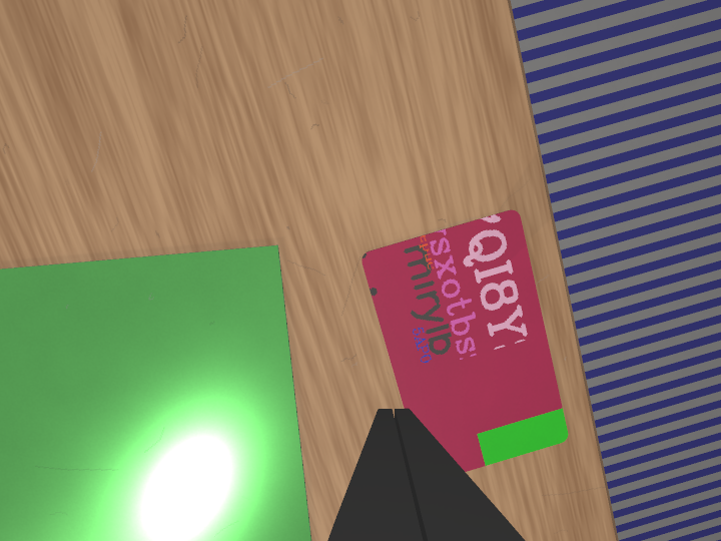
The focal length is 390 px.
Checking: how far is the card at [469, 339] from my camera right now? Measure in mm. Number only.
133
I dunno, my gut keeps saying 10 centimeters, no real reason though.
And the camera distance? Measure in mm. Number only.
133
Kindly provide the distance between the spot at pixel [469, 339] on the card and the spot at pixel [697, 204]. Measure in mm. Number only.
1300
